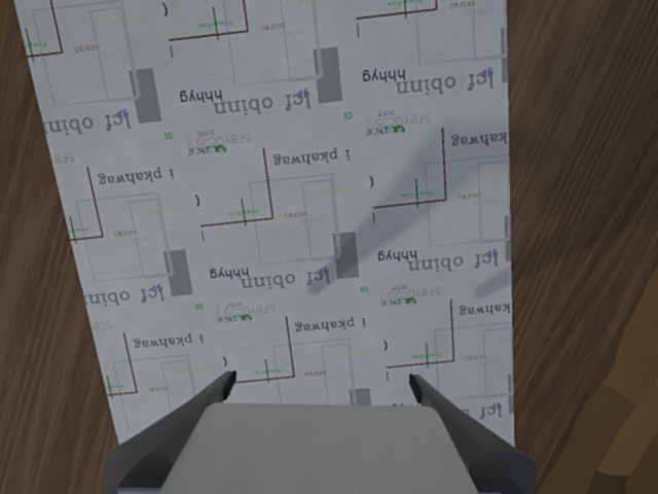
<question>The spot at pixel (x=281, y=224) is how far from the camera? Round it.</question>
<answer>approximately 18cm</answer>
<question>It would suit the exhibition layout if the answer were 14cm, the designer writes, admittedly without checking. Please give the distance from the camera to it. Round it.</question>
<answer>approximately 18cm</answer>
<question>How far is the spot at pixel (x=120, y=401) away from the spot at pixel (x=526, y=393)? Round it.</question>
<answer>approximately 21cm</answer>
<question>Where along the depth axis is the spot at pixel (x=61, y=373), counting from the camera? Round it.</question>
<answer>approximately 20cm</answer>
